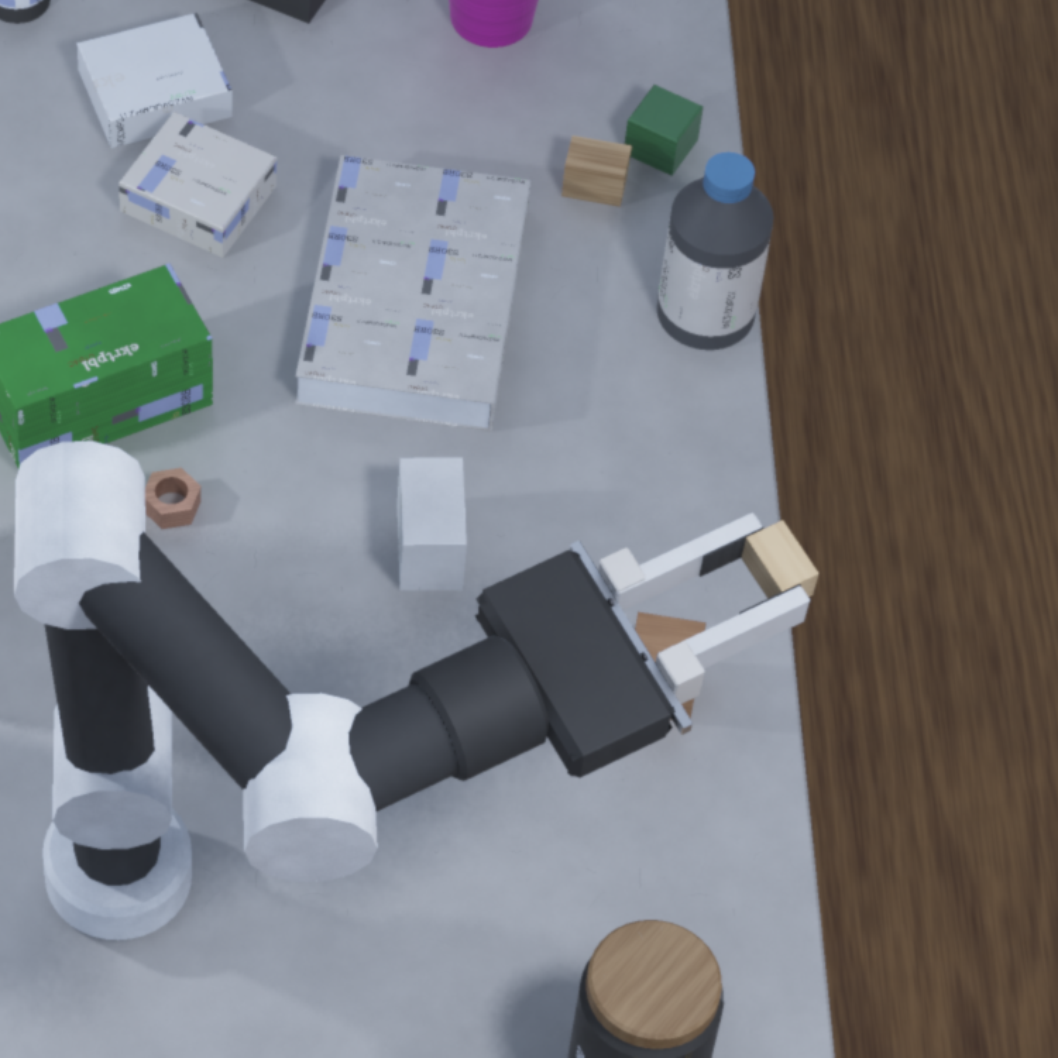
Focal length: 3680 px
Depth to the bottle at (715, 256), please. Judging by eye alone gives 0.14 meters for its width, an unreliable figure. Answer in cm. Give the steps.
Real size ≈ 6.2 cm
Edge pixels: (665, 242), (764, 259)
Apparent size = sqrt((764 - 665)^2 + (259 - 242)^2) = 100 px
Distance from the camera = focal length * real size / apparent size = 3680 * 6.2 / 100 = 228.2 cm
